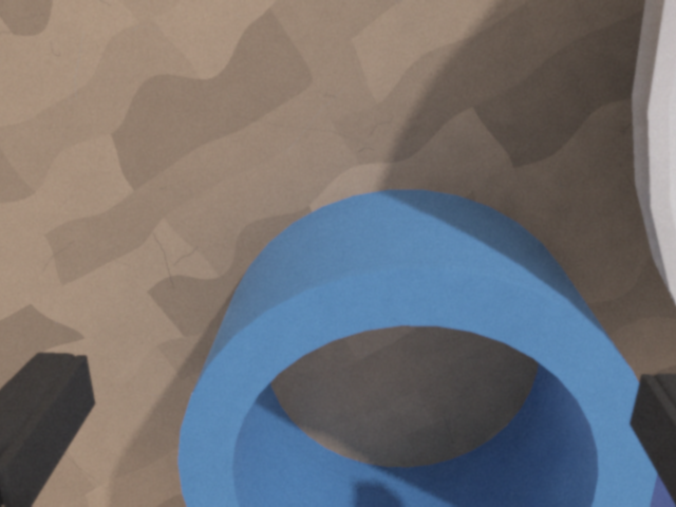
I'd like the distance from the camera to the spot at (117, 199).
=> roughly 16.4 centimetres
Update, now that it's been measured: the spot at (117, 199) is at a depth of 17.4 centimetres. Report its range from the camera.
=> 17.4 centimetres
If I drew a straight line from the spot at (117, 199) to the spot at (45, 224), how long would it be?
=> roughly 2.3 centimetres
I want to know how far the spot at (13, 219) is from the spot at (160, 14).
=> roughly 7.2 centimetres
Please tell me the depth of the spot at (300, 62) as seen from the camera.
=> roughly 15.8 centimetres
